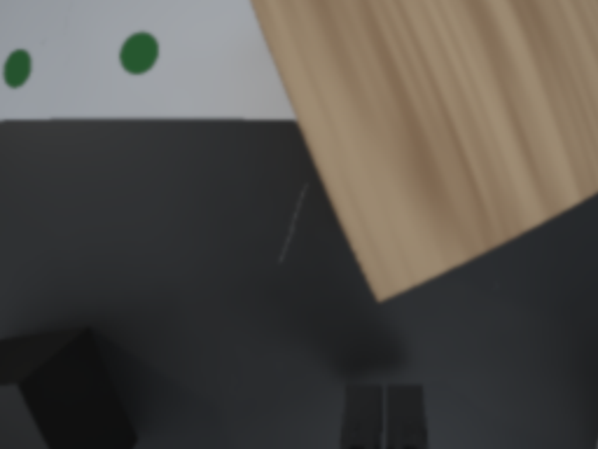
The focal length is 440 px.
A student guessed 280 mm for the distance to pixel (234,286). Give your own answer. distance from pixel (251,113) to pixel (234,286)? It comes to 44 mm.
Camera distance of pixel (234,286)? It's about 115 mm away.
